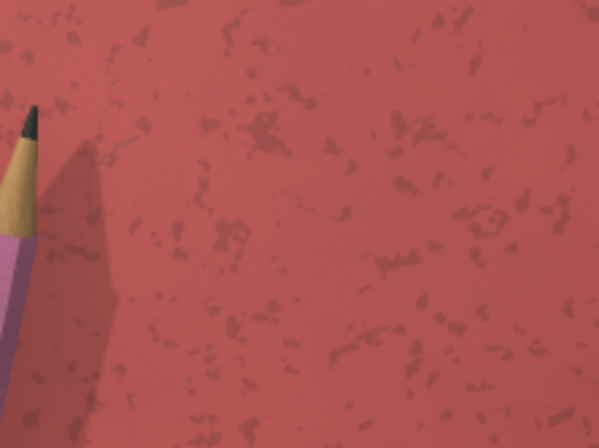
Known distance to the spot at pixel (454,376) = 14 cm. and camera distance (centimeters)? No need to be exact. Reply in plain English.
14 cm from the camera.
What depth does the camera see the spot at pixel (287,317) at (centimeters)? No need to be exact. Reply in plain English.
13 cm from the camera.
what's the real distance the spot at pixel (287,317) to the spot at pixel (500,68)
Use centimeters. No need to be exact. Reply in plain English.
It comes to 5 cm.
